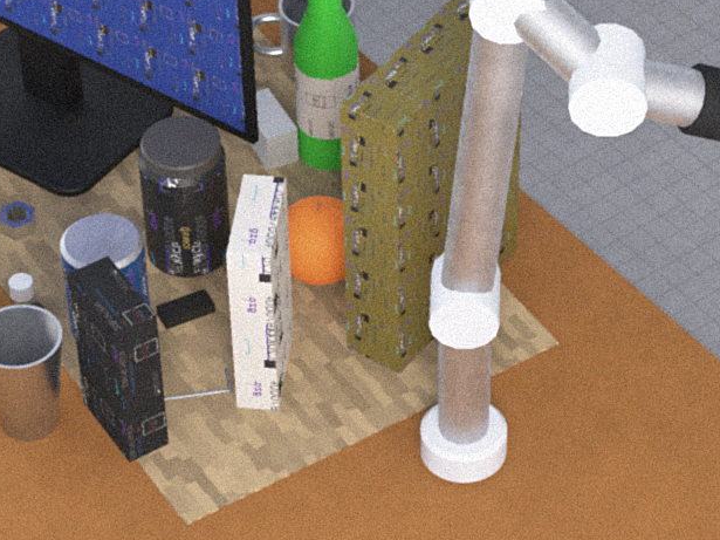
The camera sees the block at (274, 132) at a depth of 2.75 m.
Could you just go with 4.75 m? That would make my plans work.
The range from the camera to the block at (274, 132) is 2.75 m.
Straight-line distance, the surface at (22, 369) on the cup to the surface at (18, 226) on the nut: 0.28 m.
